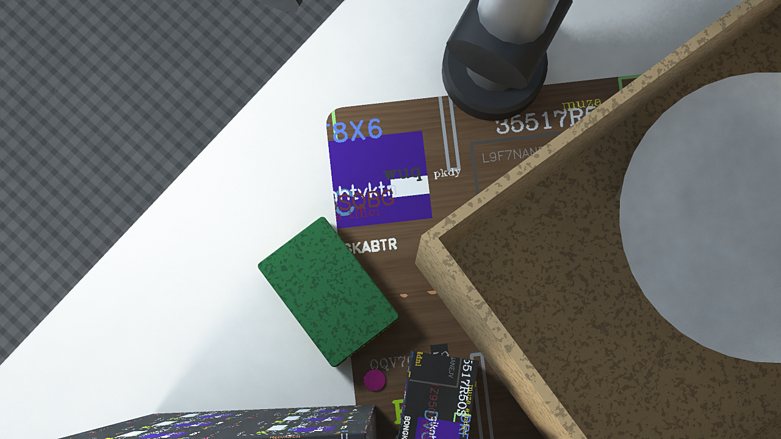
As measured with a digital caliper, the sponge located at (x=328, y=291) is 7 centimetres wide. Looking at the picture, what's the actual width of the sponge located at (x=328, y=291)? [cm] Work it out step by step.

True size = 7.0 cm (given)
There's nothing to calculate: the width is 7.0 cm.
